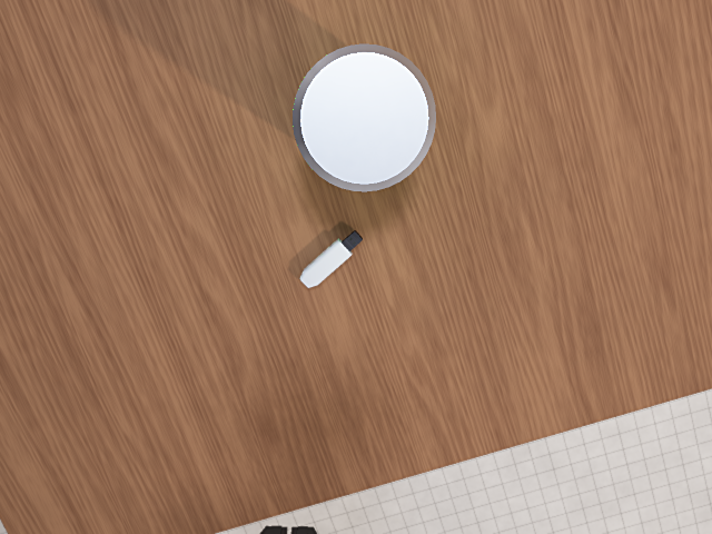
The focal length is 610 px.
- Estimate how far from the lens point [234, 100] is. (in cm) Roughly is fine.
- about 39 cm
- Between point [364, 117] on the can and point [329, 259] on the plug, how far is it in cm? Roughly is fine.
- about 15 cm
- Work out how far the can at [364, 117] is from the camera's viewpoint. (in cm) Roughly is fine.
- about 28 cm
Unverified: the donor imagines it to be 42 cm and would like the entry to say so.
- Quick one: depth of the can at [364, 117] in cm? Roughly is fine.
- about 28 cm
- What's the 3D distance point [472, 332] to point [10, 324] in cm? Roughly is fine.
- about 32 cm
